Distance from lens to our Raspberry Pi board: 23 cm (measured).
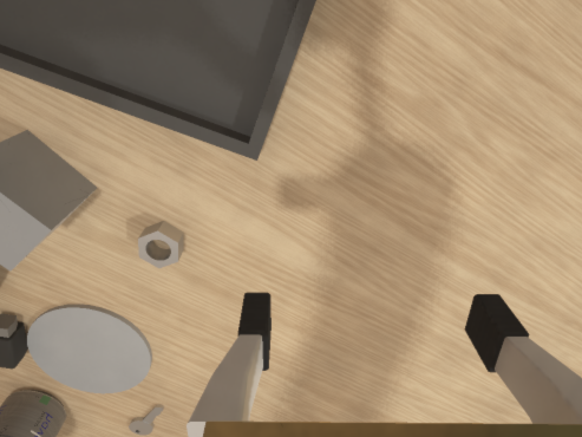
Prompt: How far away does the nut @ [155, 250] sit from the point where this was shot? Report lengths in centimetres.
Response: Approx. 25.7 cm

